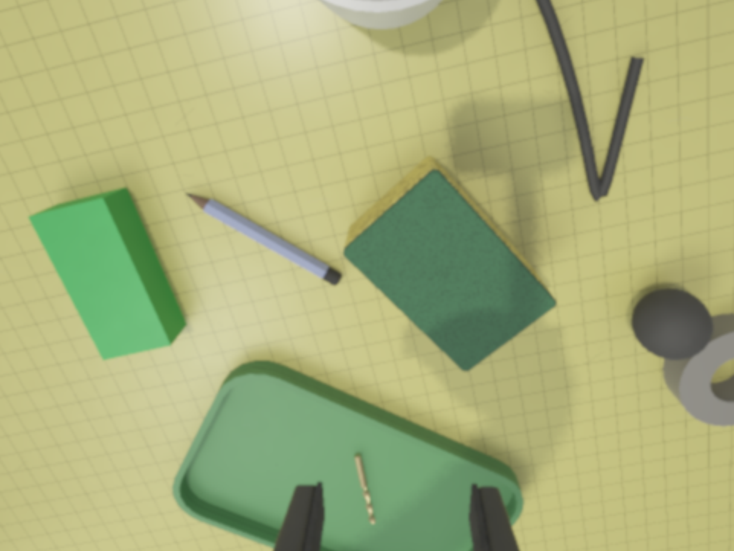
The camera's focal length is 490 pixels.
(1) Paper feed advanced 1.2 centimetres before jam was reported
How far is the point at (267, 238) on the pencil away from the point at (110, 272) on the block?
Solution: 8.3 centimetres.
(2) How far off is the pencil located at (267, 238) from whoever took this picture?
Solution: 27 centimetres.
